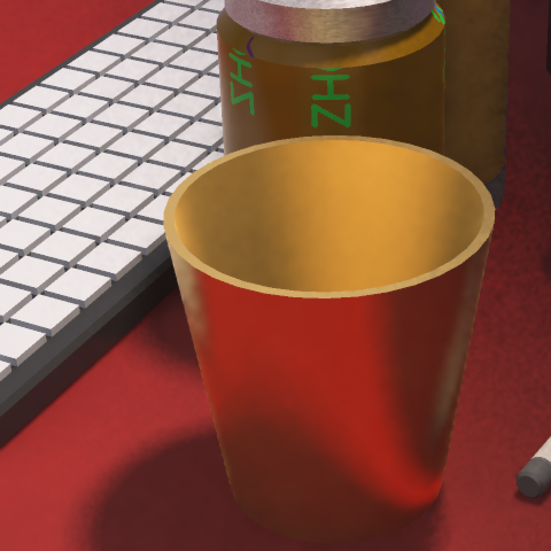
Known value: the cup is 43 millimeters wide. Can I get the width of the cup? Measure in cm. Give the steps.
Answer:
Real size ≈ 4.3 cm (your figure)
There's nothing to calculate: the width is 4.3 cm.
